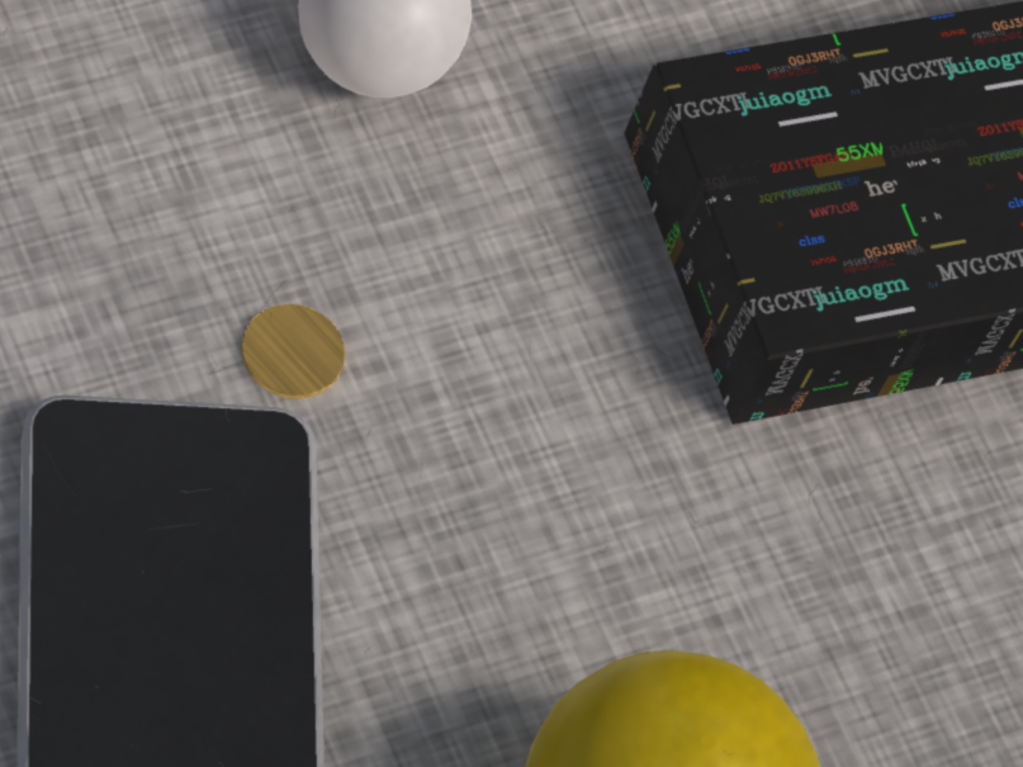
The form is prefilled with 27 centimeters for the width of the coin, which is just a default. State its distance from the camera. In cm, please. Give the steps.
Actual size ≈ 2.5 cm
Opposite edges: (244, 334), (341, 367)
Size in the image = √((341 - 244)² + (367 - 334)²) = 102 px
Focal length ≈ 4260 px
Depth = focal length × actual size / size in the image = 4260 × 2.5 / 102 = 104.4 cm
